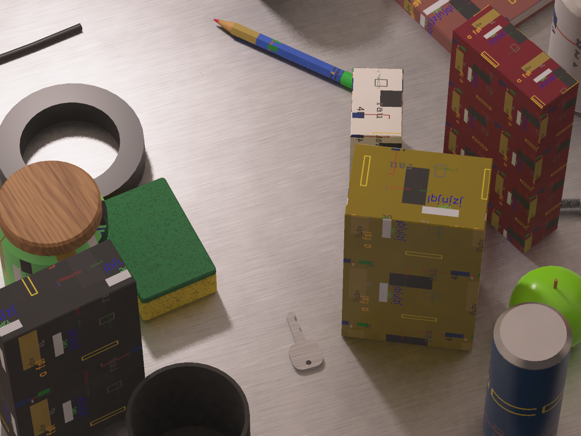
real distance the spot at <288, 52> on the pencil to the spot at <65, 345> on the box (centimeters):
39
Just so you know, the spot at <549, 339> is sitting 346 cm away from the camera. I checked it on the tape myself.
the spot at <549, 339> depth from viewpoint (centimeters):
346
